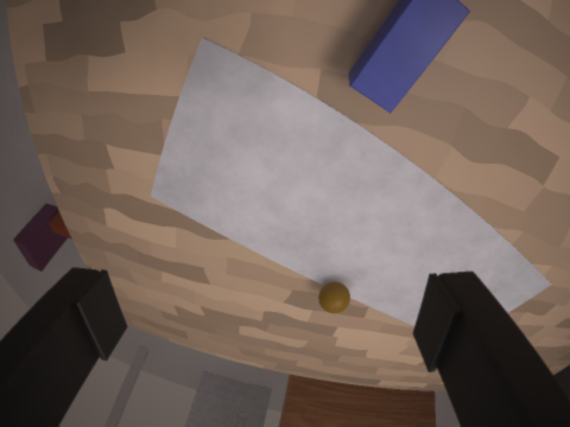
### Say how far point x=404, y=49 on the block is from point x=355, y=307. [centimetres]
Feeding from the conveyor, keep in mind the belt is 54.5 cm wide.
36.9 cm

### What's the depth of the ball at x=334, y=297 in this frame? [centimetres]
36.8 cm

